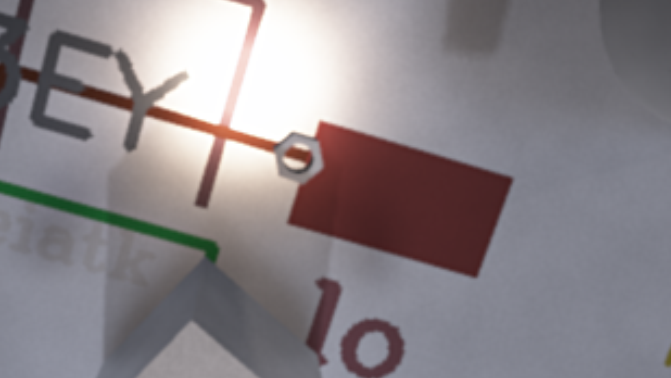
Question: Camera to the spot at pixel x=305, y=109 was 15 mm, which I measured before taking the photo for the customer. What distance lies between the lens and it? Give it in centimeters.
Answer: 15 mm can't be right. It looks like about 14.8cm.

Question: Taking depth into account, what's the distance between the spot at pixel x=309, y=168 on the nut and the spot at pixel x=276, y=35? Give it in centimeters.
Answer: 2.9cm

